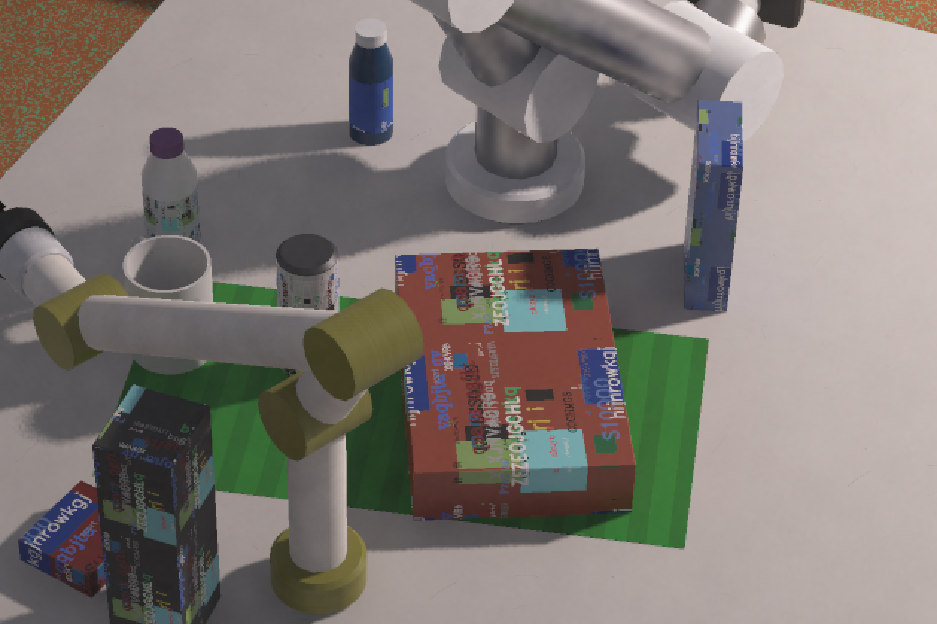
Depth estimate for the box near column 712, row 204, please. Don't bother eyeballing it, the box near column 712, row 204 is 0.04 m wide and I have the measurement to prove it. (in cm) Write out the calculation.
Actual size ≈ 4.0 cm (as stated)
Endpoints: (689, 203), (738, 208)
Size in the image = √((738 - 689)² + (208 - 203)²) = 49 px
Focal length ≈ 2690 px
Distance from the camera = focal length × actual size / size in the image = 2690 × 4.0 / 49 = 219.6 cm
